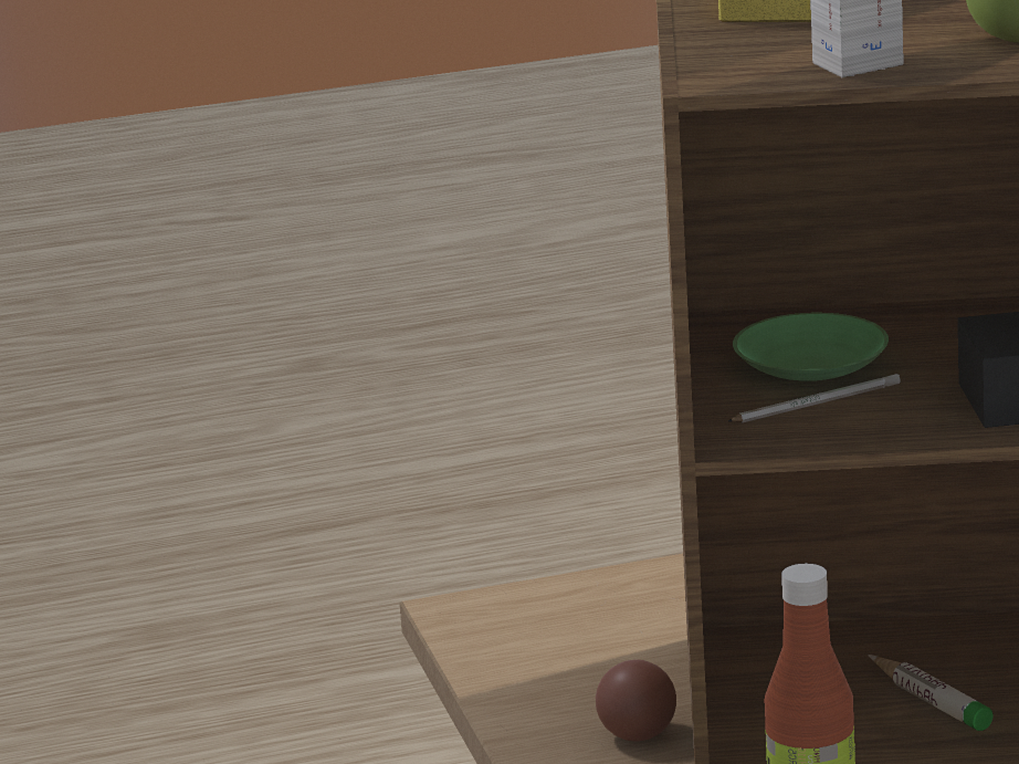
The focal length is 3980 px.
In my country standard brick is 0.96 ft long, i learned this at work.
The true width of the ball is 0.2 ft.
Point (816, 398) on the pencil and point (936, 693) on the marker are 0.9 ft apart.
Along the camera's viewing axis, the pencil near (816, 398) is 9.2 ft out.
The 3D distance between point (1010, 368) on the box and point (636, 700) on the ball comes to 1.3 ft.
